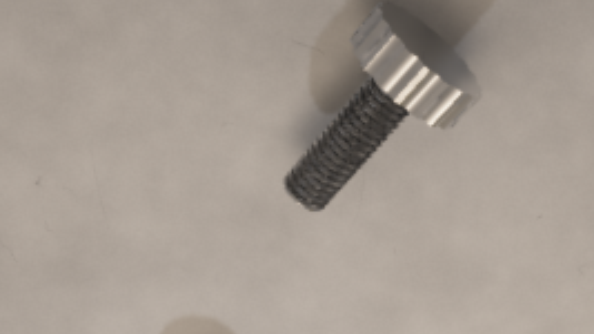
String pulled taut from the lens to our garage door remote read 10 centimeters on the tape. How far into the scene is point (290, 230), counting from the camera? ~27.7 centimeters
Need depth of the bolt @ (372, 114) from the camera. ~22.5 centimeters
